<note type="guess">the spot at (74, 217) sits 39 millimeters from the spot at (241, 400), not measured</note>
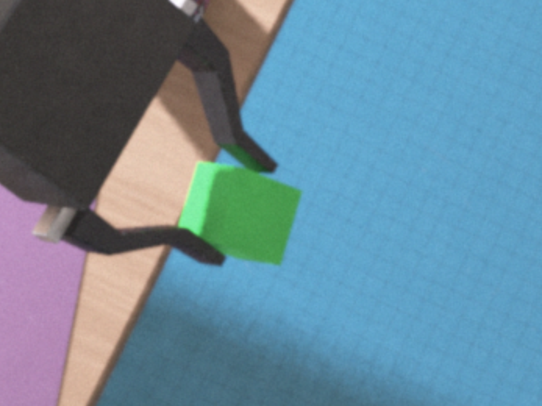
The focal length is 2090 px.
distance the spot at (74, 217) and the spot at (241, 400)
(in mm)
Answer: 1163 millimeters
